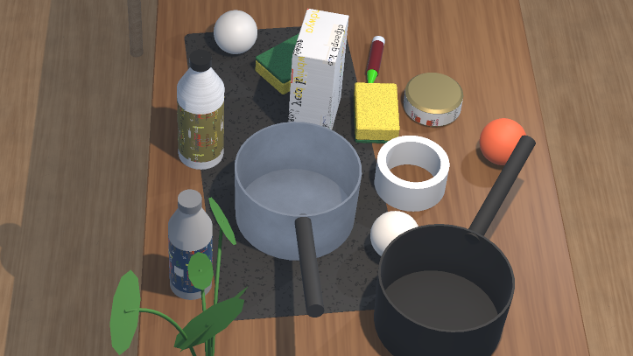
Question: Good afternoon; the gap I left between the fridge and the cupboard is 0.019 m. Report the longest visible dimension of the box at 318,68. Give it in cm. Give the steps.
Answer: Depth ≈ 201.4 cm
Edge pixels: (312, 122), (323, 11)
Size in pixels = √((323 − 312)² + (122 − 11)²) = 112 px
Focal length ≈ 1430 px
Physical size = depth × size in pixels / focal length = 201.4 × 112 / 1430 = 15.8 cm
